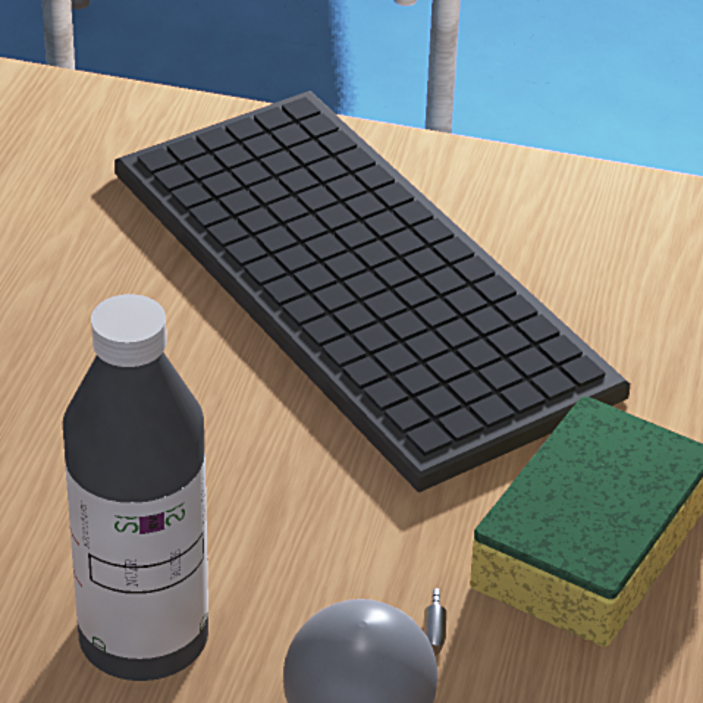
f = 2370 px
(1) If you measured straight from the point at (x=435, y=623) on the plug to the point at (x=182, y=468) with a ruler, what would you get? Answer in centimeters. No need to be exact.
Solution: 16
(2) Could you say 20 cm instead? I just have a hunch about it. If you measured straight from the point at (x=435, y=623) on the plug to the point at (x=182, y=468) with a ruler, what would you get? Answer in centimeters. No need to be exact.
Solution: 16
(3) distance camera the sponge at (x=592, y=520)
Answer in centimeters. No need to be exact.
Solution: 109
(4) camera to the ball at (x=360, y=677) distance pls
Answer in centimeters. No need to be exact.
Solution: 99
